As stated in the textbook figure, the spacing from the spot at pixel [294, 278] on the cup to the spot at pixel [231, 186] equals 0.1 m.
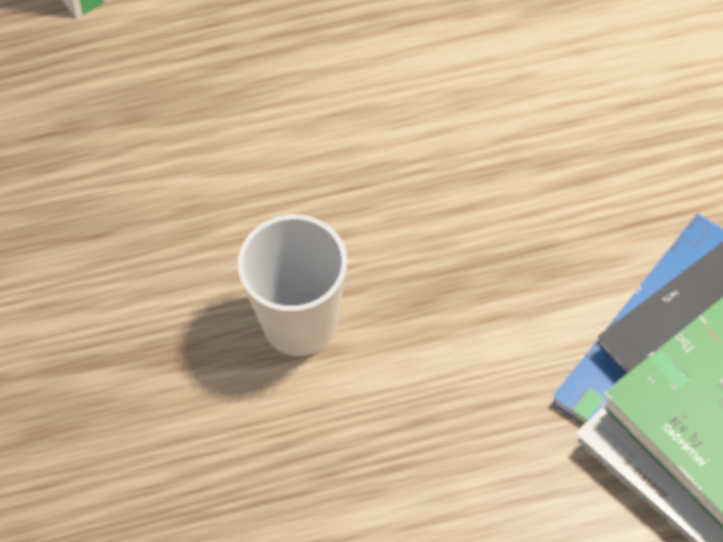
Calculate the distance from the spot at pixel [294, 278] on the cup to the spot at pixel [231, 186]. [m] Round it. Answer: 0.1 m
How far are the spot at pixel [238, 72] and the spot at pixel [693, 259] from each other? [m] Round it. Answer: 0.4 m
